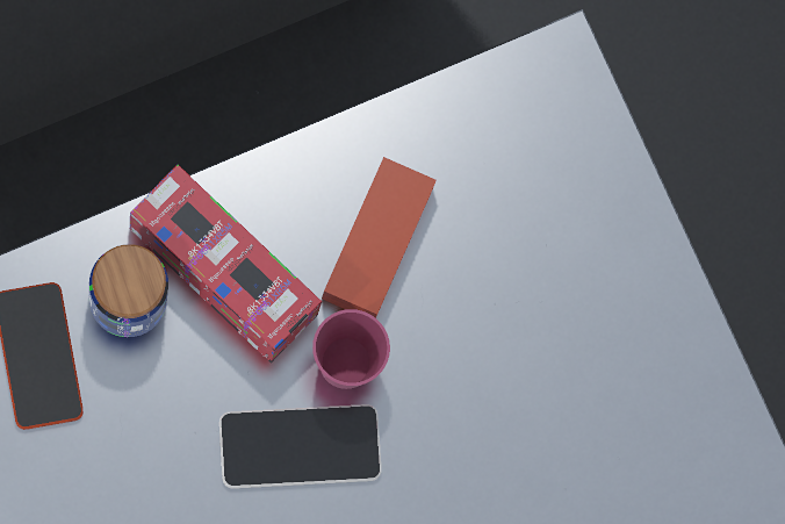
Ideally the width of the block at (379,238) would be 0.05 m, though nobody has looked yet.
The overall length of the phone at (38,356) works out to 0.14 m.
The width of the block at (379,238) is 0.06 m.
